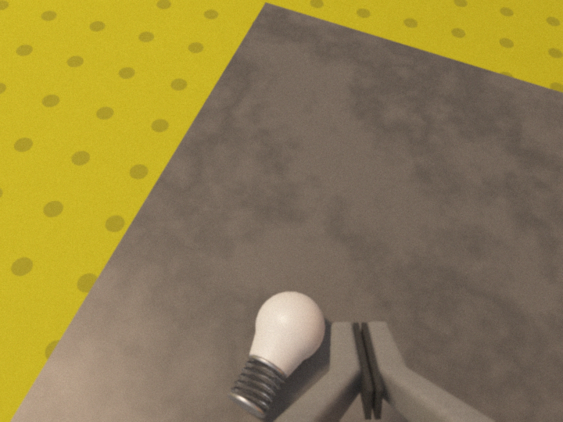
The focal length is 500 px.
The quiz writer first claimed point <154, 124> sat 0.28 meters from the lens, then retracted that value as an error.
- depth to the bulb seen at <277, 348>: 0.189 meters
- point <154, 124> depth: 0.268 meters
